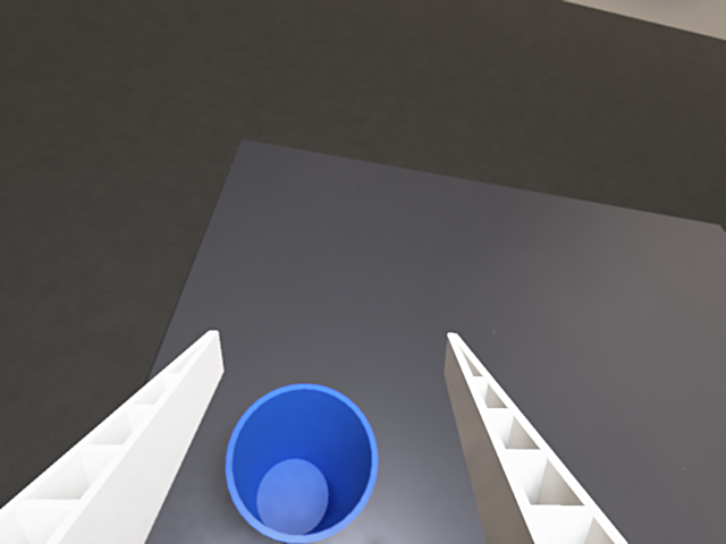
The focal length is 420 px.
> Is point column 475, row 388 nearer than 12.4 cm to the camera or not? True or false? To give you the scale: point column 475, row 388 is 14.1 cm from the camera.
False
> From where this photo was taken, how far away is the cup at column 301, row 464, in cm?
39.6 cm
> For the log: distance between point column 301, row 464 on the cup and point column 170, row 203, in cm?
158.4 cm
